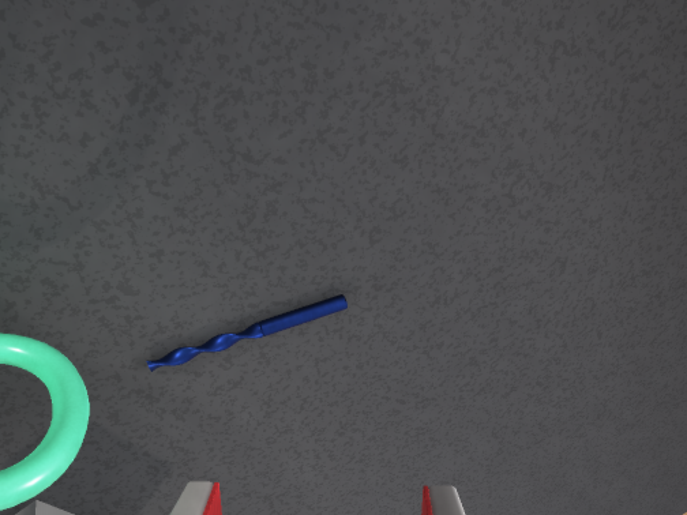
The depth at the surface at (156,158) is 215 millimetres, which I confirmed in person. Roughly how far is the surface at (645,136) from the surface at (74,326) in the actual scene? around 297 millimetres
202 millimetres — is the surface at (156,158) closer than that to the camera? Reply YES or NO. NO
